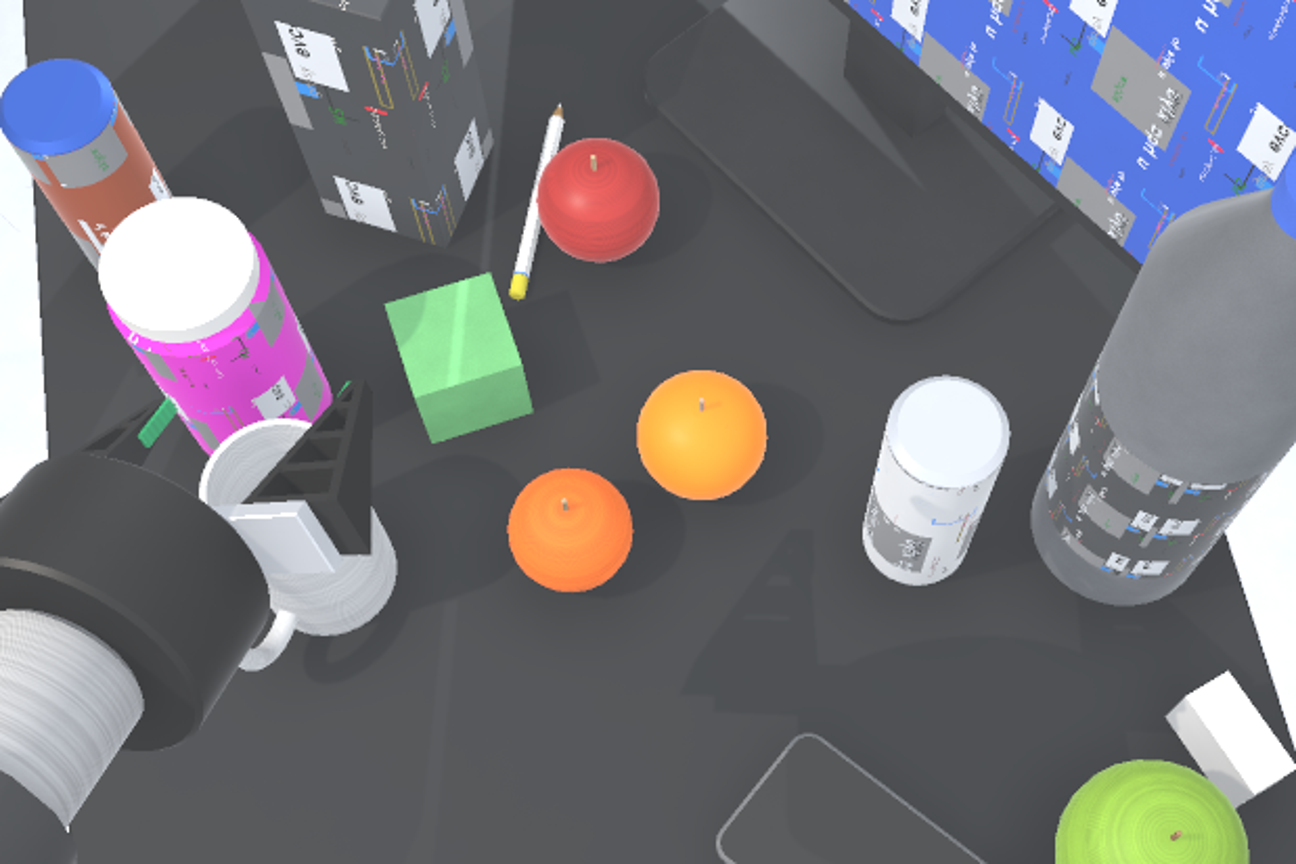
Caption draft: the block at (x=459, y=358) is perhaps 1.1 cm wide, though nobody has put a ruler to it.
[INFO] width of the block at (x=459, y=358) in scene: 5.4 cm
